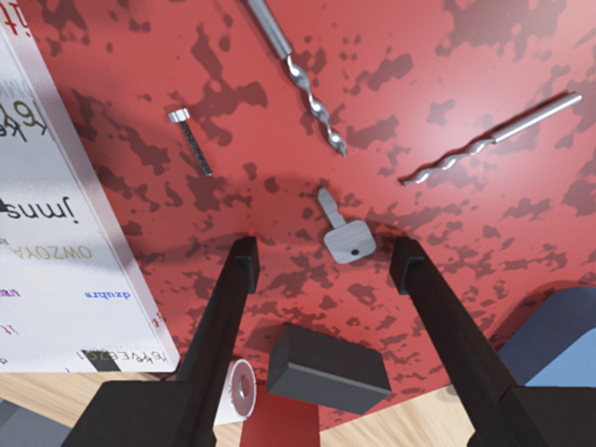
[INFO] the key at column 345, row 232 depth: 114 mm.
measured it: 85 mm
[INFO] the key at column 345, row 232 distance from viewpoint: 85 mm.
